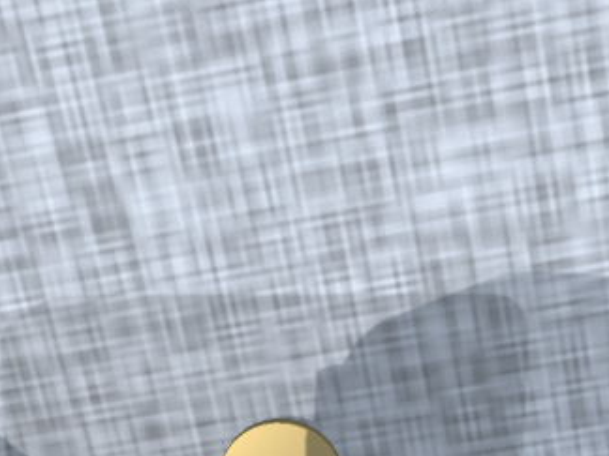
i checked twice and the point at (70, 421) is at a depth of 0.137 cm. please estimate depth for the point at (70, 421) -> About 0.137m, going by the photo. Is 0.137 cm a typo?
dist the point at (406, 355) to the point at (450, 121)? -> 0.036m.
